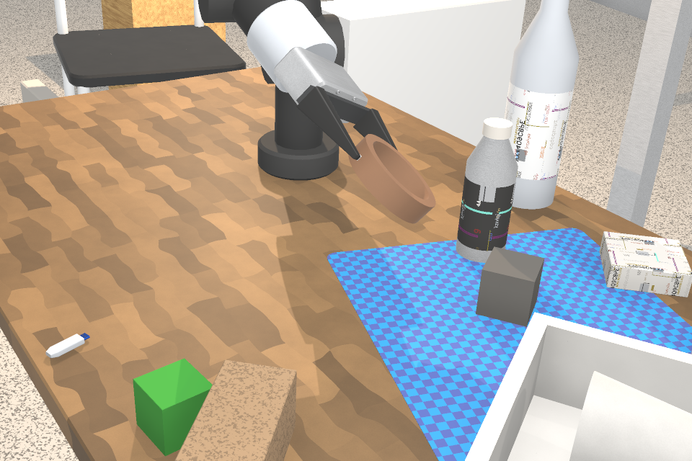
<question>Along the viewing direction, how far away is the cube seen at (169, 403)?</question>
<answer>618 millimeters</answer>
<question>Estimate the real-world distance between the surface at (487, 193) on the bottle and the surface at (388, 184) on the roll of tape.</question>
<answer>156 millimeters</answer>
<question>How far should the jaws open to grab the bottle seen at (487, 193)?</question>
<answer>52 millimeters</answer>
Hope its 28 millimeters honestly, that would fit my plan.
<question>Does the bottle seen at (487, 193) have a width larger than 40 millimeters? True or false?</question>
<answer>True</answer>
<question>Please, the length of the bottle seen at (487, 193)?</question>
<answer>157 millimeters</answer>
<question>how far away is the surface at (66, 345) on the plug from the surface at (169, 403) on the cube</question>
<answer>170 millimeters</answer>
